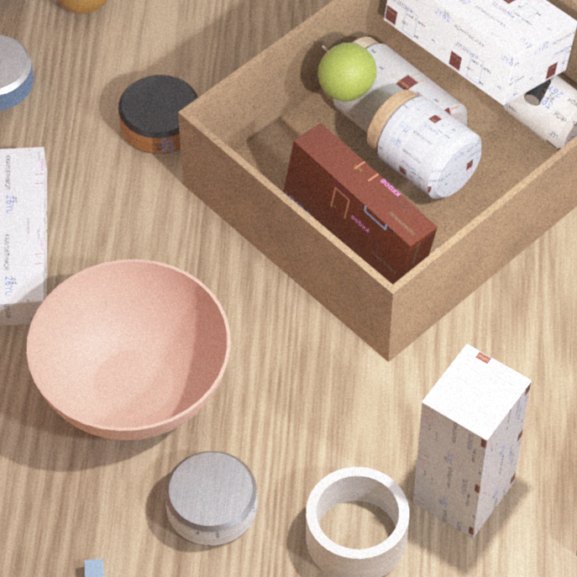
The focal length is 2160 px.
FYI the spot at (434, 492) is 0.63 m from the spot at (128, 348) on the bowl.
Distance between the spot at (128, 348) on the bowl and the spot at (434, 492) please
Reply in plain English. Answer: From what you told me, 0.63 m.
